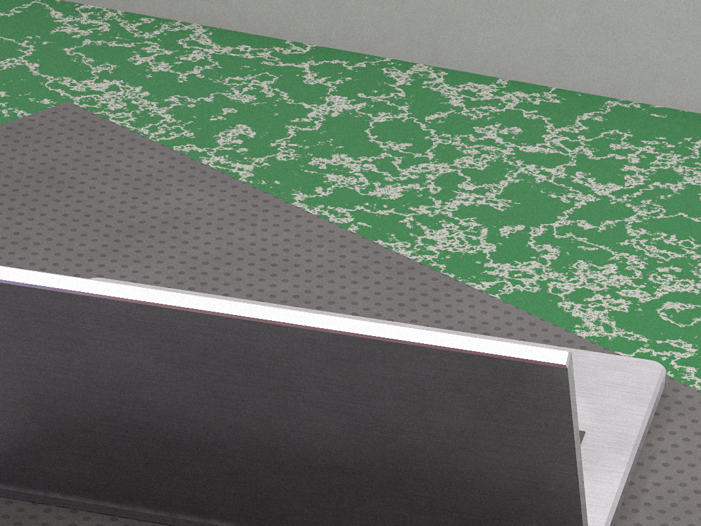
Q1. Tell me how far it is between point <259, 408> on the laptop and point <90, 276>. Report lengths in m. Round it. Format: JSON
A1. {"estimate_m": 0.37}

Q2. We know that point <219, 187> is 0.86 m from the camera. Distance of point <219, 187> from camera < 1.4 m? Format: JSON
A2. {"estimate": true}

